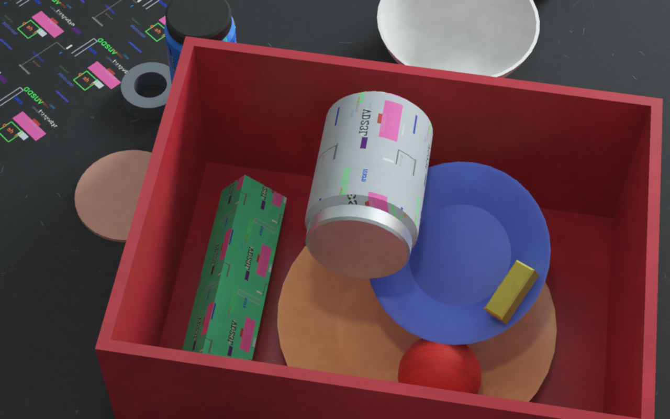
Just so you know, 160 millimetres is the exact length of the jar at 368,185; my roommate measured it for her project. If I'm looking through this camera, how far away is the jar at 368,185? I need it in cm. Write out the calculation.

True size = 16.0 cm (as stated)
Endpoints: (351, 276), (388, 93)
Size in pixels = sqrt((388 - 351)^2 + (276 - 93)^2) = 187 px
Focal length: about 1330 px
Distance = focal length * true size / size in pixels = 1330 * 16.0 / 187 = 113.8 cm
